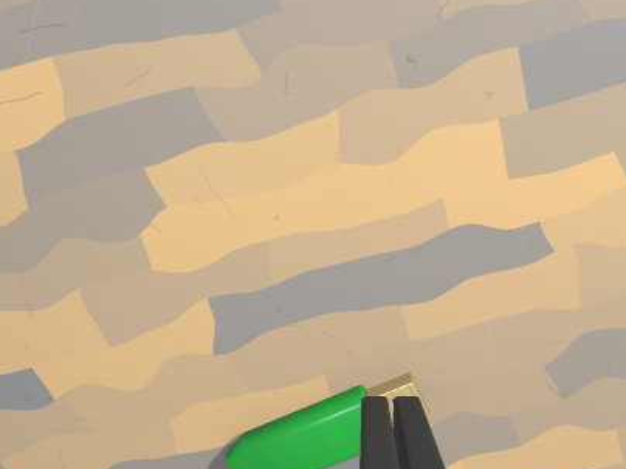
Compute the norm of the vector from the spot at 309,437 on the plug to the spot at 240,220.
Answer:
5.6 centimetres
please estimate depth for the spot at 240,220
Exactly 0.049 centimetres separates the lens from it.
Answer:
Roughly 14.6 centimetres. The 0.049 centimetres figure must have the wrong number or unit.
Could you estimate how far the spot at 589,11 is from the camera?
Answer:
13 centimetres
